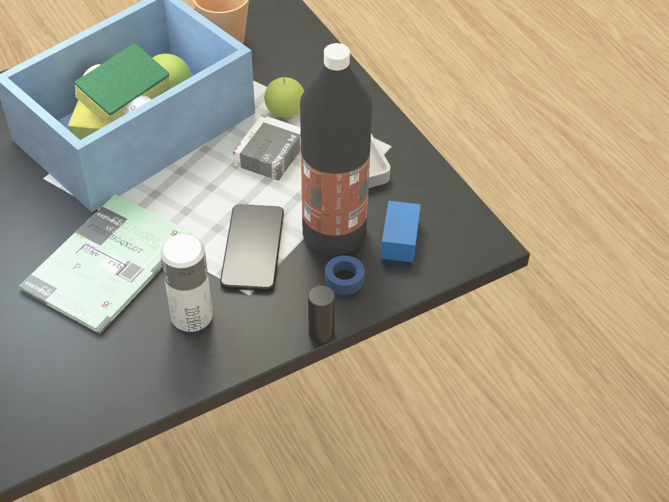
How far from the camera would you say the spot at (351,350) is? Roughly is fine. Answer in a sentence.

The depth of the spot at (351,350) is 2.3 m.

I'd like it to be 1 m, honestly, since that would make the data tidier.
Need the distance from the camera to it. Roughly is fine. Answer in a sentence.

The range from the camera to the spot at (351,350) is 2.3 m.

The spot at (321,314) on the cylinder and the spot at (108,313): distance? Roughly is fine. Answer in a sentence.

Going straight from the spot at (321,314) on the cylinder to the spot at (108,313) covers 0.3 m.

